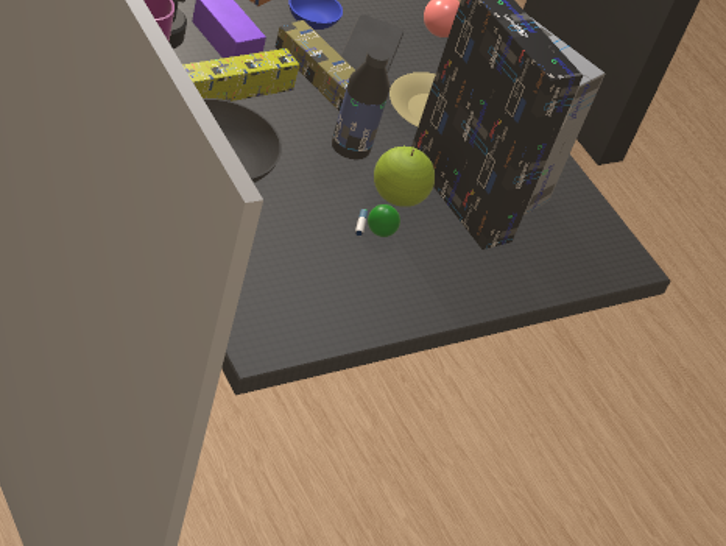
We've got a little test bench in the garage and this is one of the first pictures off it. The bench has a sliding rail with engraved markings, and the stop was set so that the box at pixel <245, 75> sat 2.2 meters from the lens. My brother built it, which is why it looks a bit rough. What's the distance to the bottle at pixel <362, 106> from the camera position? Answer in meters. 2.12 meters.
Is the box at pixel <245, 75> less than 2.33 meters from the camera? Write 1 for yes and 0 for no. 1
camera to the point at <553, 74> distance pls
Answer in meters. 1.91 meters.
